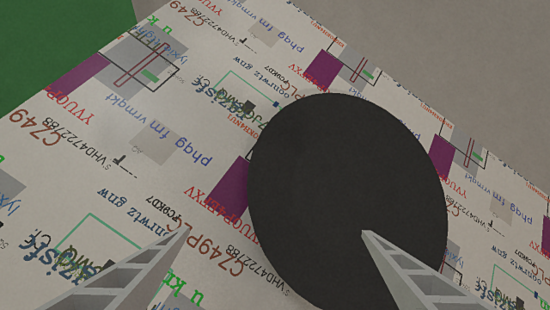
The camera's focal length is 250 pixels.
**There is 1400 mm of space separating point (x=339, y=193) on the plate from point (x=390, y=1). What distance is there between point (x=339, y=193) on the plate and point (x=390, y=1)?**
As the crow flies, point (x=339, y=193) on the plate to point (x=390, y=1) is 1400 mm.

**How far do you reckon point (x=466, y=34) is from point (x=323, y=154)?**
Taking depth into account, point (x=466, y=34) and point (x=323, y=154) are 1617 mm apart.

